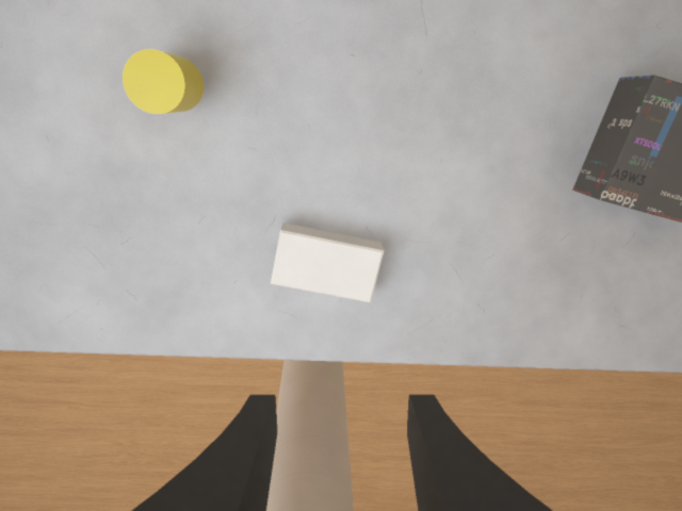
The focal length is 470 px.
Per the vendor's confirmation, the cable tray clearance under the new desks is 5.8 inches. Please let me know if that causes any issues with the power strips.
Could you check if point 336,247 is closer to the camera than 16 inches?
Yes
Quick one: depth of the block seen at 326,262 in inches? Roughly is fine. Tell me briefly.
Somewhere near 11 inches.
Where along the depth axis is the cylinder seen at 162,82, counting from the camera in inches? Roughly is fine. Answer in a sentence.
Its depth is about 9 inches.
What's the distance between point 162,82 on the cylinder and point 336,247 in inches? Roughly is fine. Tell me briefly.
Somewhere around 5 inches.
